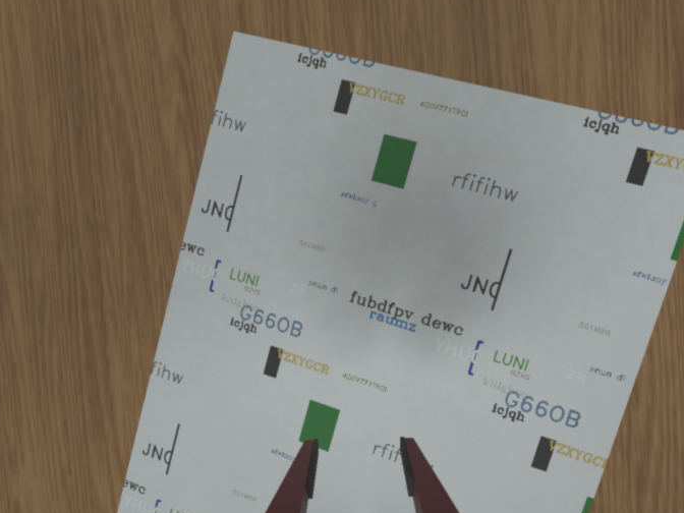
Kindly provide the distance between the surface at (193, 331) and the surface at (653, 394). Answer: ~20.5 cm
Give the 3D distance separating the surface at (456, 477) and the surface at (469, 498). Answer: About 1.1 cm, straight-line.
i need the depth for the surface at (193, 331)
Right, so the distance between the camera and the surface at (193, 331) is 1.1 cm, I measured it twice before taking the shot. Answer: It looks closer to 21.7 cm, so I'd double-check that 1.1 cm.
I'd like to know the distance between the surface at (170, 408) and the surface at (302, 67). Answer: It comes to 17.6 cm.
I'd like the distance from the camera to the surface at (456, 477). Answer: The surface at (456, 477) sits about 19.5 cm away.
